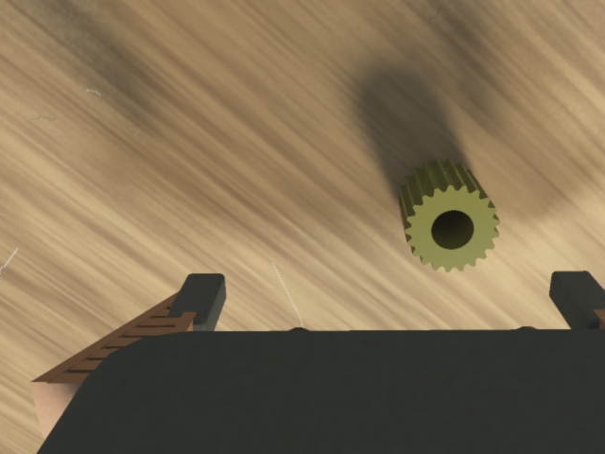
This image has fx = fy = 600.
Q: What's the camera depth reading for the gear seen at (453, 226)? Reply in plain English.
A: 0.156 m.
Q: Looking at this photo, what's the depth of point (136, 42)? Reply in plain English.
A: Roughly 0.154 m from the viewpoint.
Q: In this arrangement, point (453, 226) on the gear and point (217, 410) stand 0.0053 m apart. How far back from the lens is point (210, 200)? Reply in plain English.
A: I'd estimate 0.169 m.
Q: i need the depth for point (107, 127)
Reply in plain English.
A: Its depth is about 0.163 m.
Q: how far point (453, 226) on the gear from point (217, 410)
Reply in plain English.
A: 0.0053 m can't be right. It looks like about 0.102 m.
